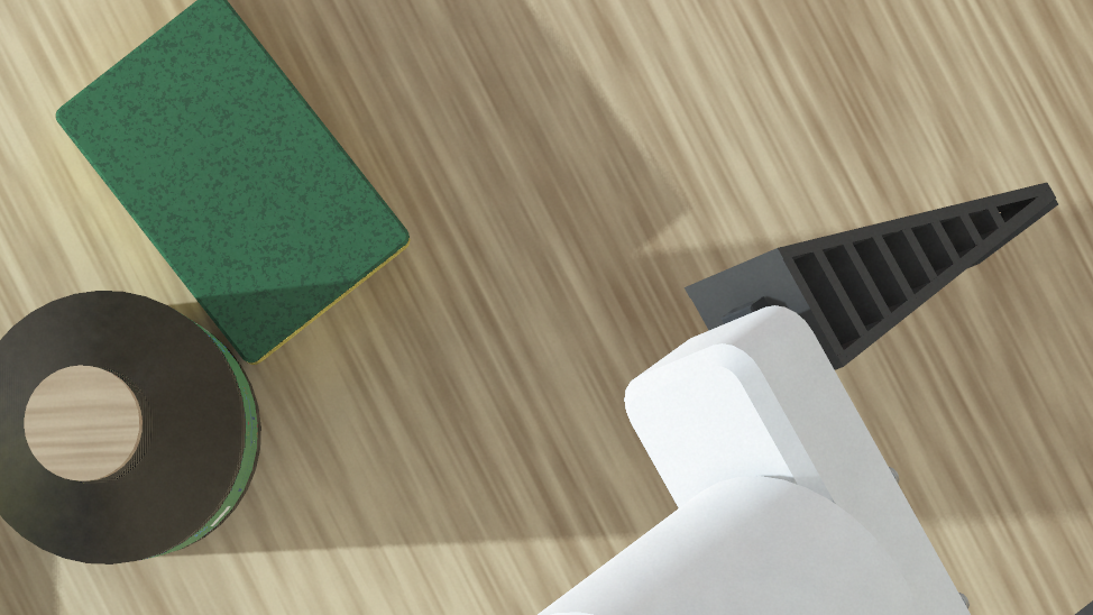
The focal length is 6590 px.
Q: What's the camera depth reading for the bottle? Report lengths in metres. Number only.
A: 1.71
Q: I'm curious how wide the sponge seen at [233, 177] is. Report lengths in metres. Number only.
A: 0.06
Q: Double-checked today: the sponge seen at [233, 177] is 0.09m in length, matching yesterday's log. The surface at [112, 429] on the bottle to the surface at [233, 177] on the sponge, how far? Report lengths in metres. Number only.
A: 0.26
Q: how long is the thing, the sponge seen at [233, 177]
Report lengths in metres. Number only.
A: 0.09
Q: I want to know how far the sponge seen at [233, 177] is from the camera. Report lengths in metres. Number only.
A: 1.83
